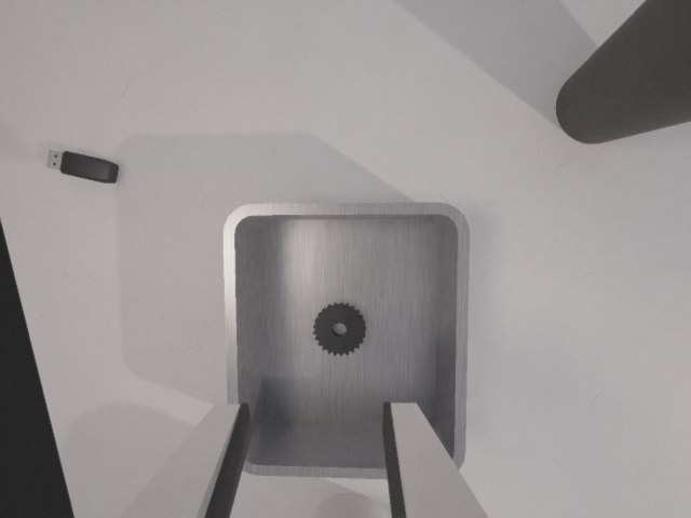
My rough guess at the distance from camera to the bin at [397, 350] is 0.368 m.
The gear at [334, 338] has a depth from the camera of 0.225 m.
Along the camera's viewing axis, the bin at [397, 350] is 0.231 m out.
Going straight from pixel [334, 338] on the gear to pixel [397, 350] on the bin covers 0.044 m.
